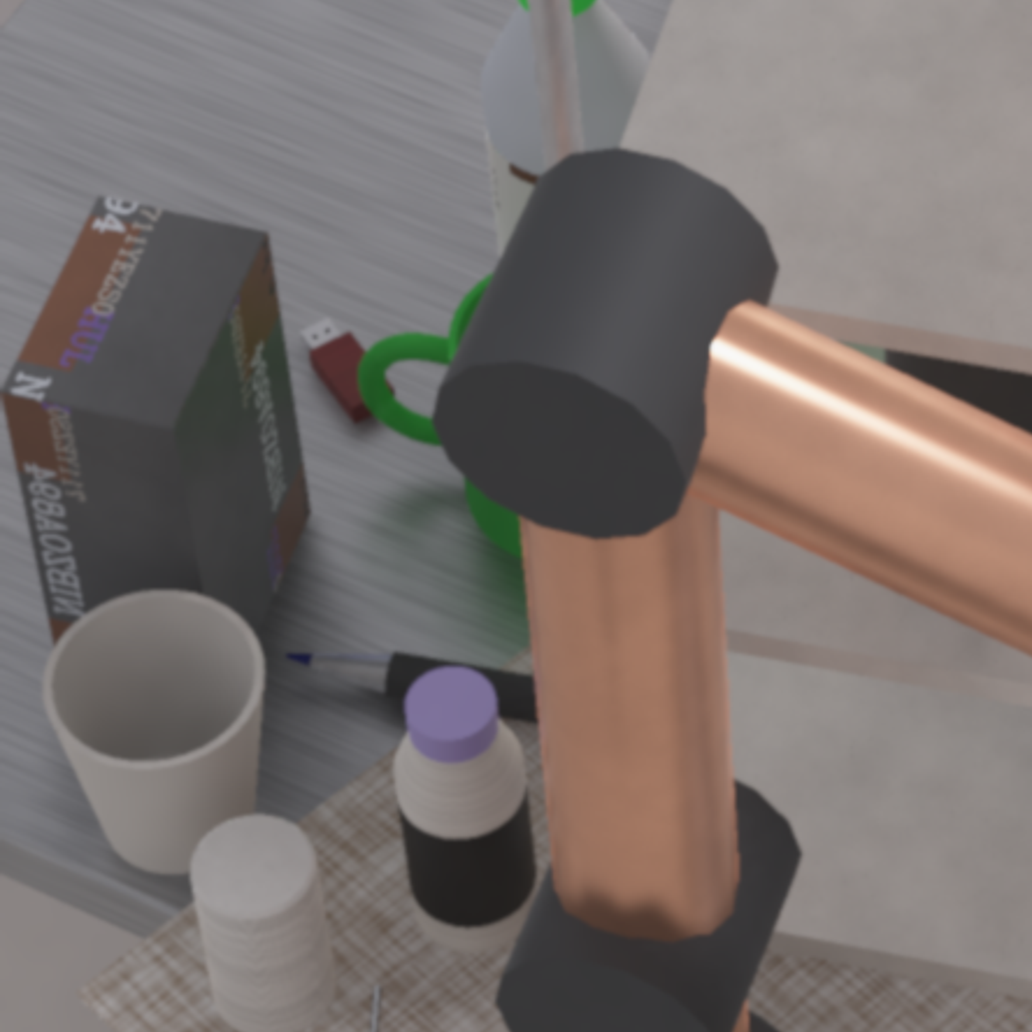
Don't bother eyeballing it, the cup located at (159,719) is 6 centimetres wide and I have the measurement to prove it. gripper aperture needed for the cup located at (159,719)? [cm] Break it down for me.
Real size = 6.0 cm (as stated)
There's nothing to calculate: the width is 6.0 cm.
